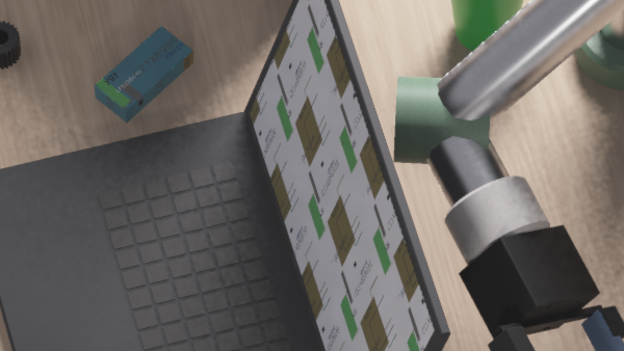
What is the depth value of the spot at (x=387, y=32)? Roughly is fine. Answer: 4.1 meters
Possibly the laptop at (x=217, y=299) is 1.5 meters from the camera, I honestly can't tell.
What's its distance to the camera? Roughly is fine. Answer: 4 meters
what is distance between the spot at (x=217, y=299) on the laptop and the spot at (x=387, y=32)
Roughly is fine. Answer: 0.3 meters
